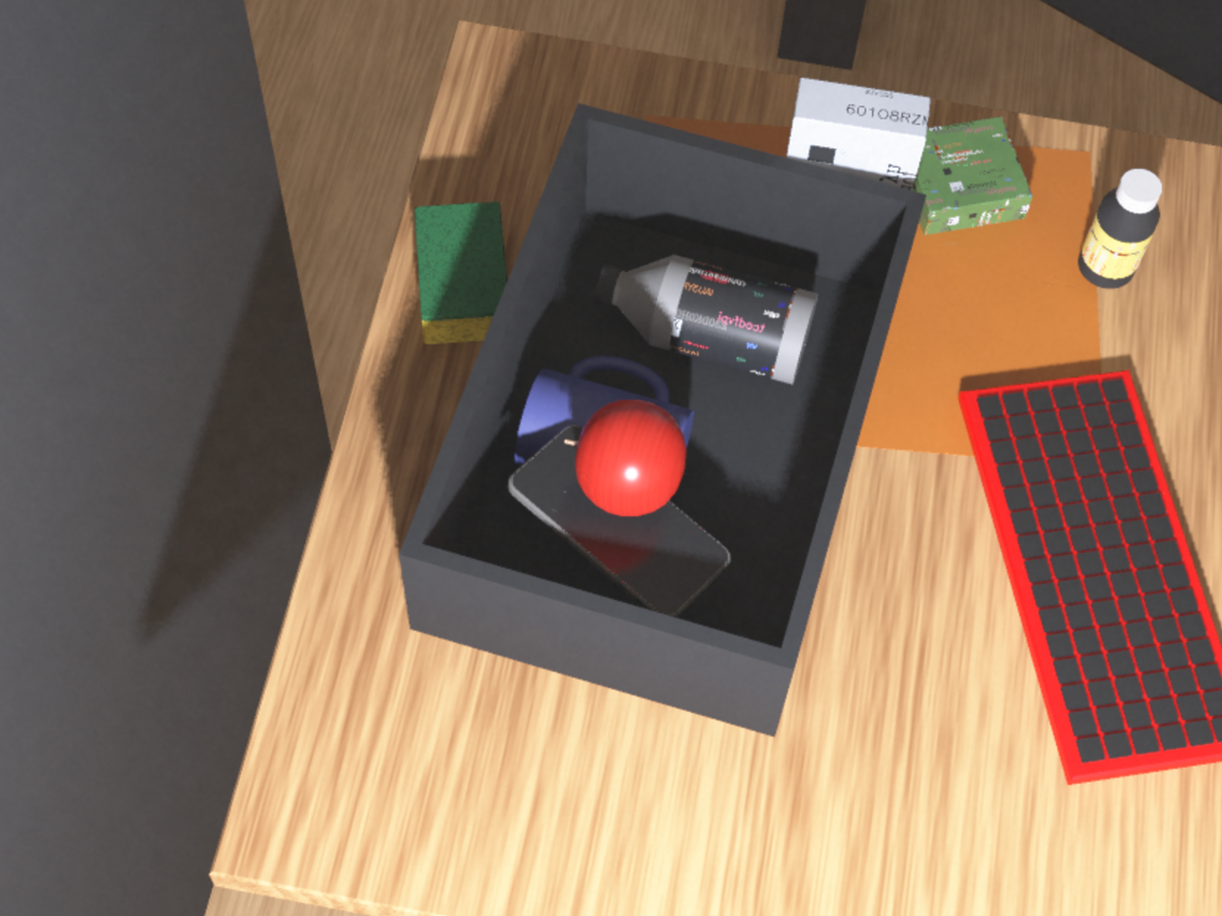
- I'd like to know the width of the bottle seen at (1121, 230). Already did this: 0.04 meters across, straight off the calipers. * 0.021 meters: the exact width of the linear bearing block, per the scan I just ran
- 0.04 meters
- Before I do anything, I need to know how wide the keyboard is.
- 0.13 meters
